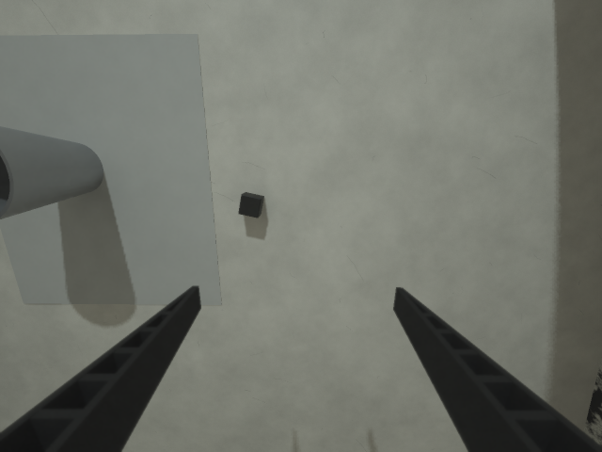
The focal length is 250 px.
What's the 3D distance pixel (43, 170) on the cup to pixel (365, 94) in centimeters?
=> 32 centimetres
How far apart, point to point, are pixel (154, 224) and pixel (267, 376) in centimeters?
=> 27 centimetres
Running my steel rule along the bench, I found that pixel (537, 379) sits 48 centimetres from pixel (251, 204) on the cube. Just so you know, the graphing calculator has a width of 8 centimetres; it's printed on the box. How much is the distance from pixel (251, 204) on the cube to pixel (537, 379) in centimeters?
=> 48 centimetres
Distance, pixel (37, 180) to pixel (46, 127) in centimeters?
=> 12 centimetres
